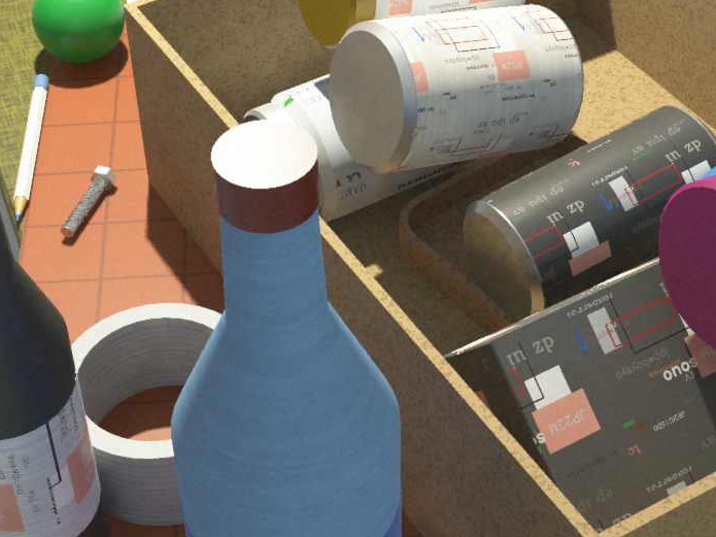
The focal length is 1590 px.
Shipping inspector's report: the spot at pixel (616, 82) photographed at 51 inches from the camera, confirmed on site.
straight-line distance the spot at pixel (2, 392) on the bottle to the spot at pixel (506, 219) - 14 inches.
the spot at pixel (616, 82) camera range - 51 inches.
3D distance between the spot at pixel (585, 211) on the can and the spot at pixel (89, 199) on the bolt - 15.3 inches.
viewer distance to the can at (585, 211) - 40.3 inches.
